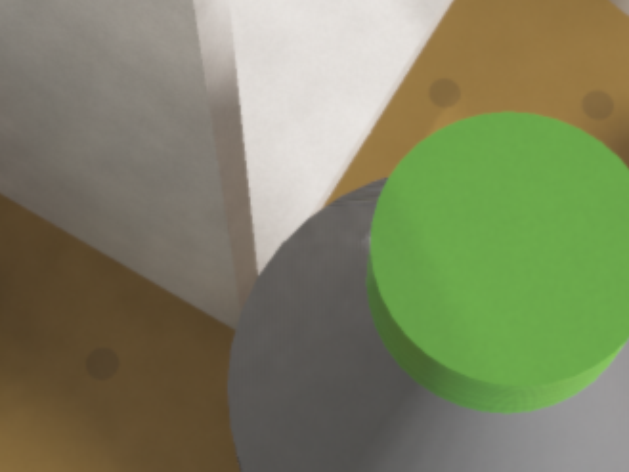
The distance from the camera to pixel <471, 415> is 18.2cm.
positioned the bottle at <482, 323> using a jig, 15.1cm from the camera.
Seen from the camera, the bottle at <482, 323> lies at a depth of 15.1cm.
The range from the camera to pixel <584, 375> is 15.2cm.
